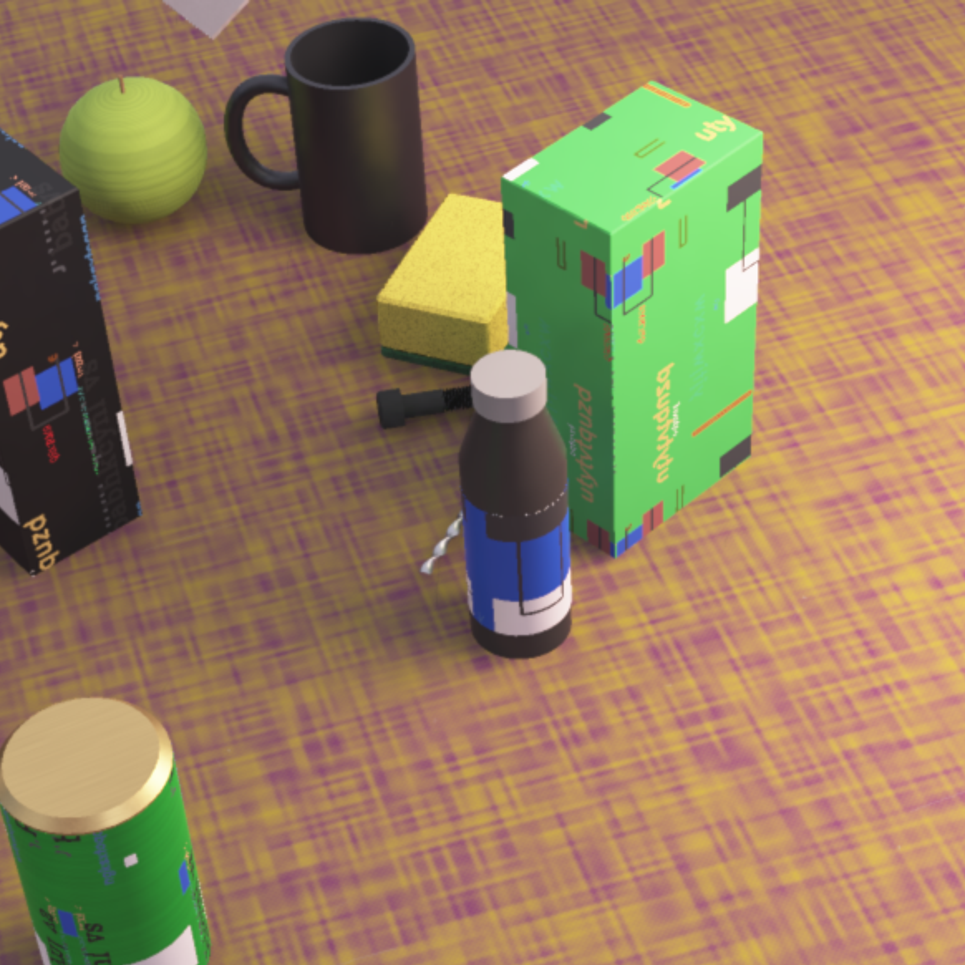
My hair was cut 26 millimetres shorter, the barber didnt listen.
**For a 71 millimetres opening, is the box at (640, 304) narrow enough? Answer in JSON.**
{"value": false}

